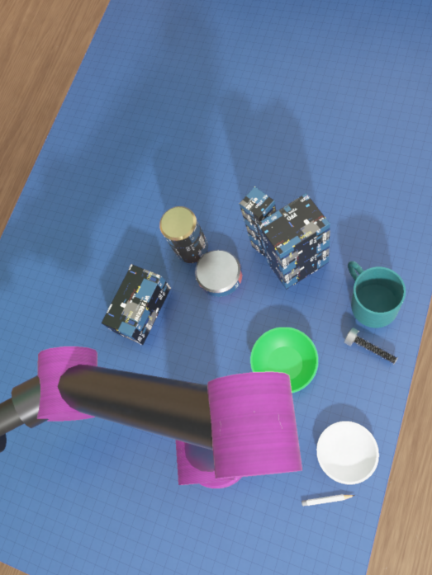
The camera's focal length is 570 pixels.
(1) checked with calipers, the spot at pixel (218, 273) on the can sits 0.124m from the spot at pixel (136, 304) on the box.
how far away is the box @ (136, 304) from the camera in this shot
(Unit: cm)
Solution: About 79cm
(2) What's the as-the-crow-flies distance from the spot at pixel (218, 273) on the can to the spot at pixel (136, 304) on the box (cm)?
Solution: 12.4cm
